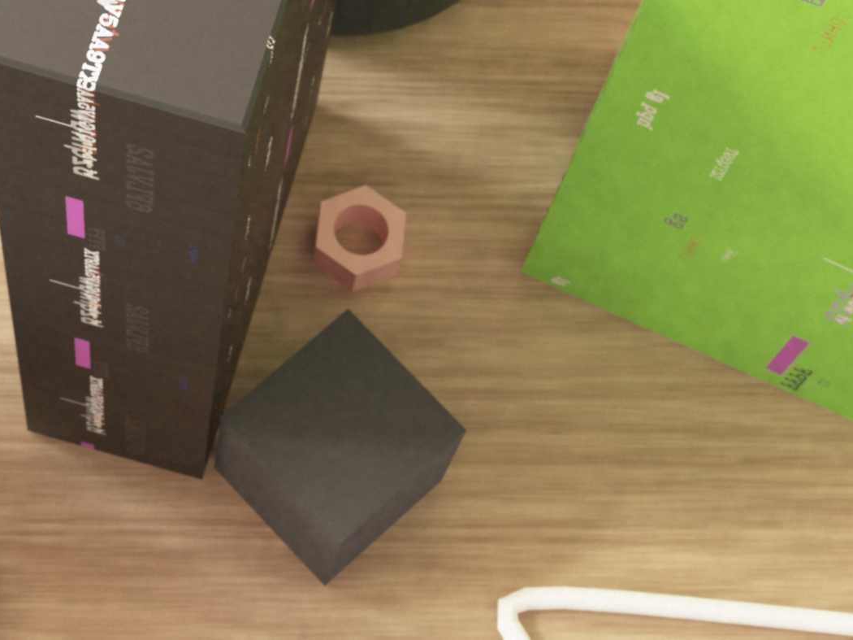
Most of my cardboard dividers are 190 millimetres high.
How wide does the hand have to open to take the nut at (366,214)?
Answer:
About 19 millimetres across.
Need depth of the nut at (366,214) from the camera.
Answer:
Depth: 464 millimetres.
